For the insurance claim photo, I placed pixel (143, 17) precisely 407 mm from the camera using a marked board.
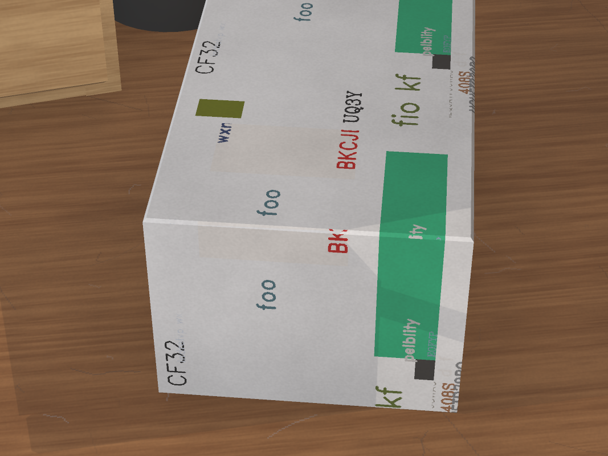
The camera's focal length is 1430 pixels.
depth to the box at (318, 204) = 273 mm
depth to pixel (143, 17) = 407 mm
